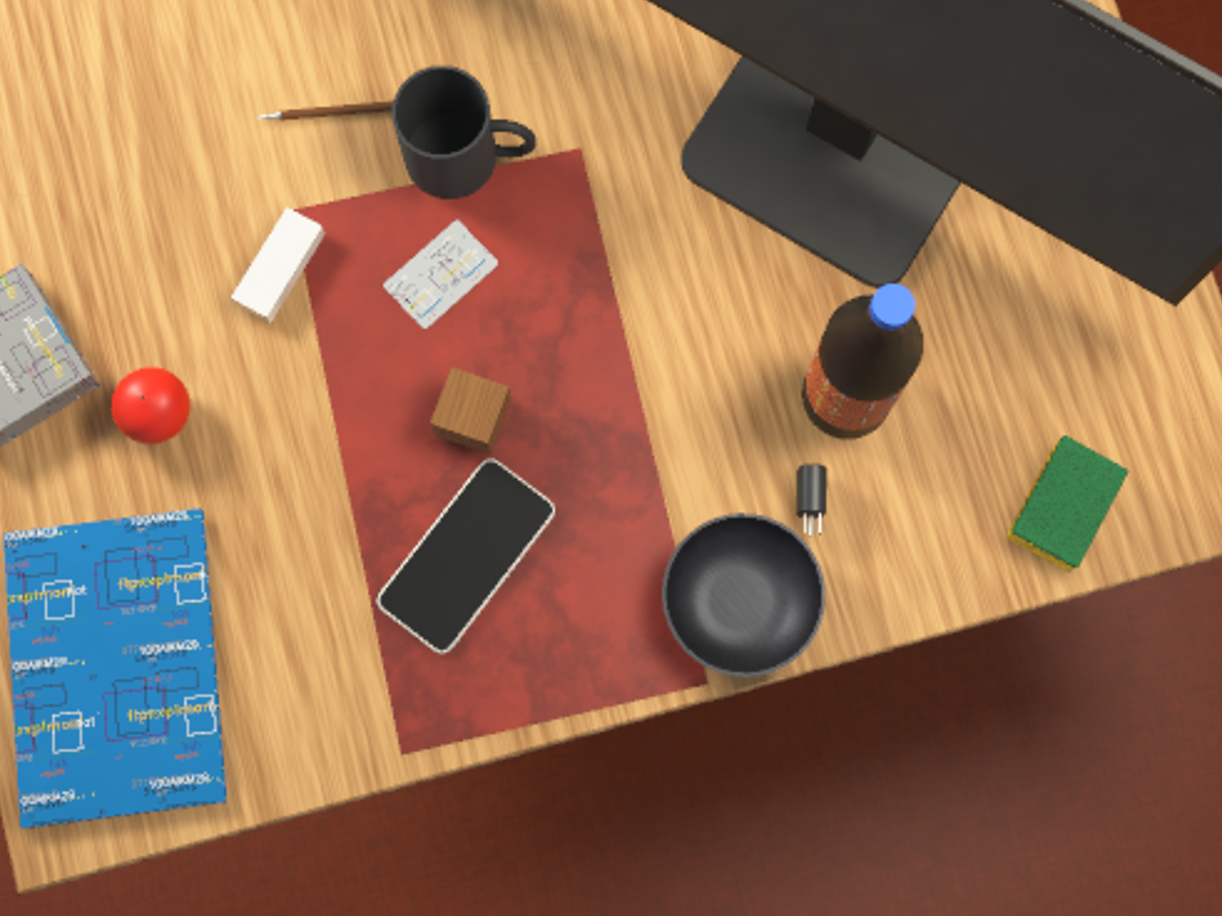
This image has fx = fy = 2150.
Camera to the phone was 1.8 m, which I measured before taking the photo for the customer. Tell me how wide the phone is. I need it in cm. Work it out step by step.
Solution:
Depth ~ 180.0 cm, as given
Edges: (432, 529), (501, 582)
Apparent span = sqrt((501 - 432)**2 + (582 - 529)**2) = 87 px
True span = depth * apparent span / focal length = 180.0 * 87 / 2150 = 7.3 cm
